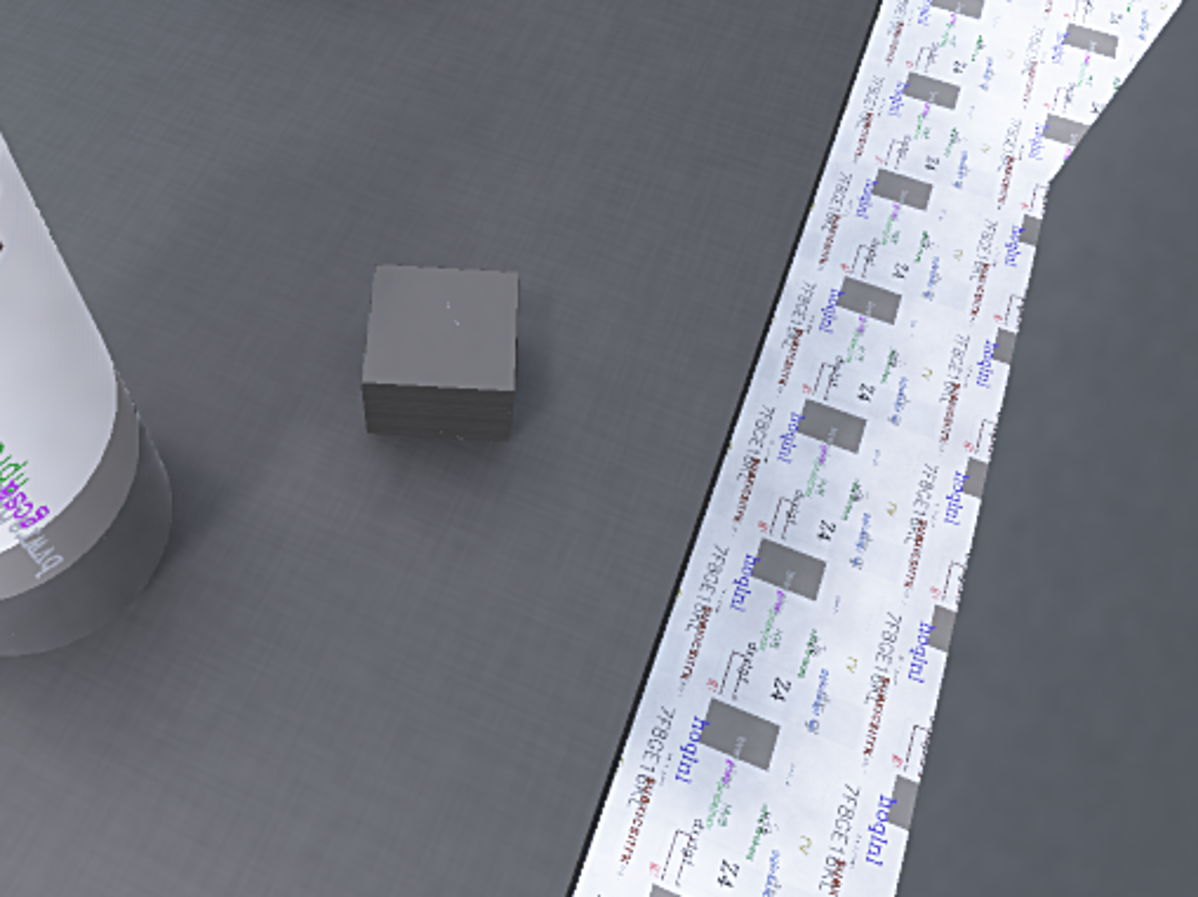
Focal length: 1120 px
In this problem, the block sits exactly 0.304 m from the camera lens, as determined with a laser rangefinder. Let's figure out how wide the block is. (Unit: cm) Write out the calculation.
Distance from the camera ≈ 30.4 cm (given)
Opposite edges: (365, 348), (515, 357)
Size in pixels = √((515 - 365)² + (357 - 348)²) = 150 px
Real size = distance from the camera × size in pixels / focal length = 30.4 × 150 / 1120 = 4.1 cm
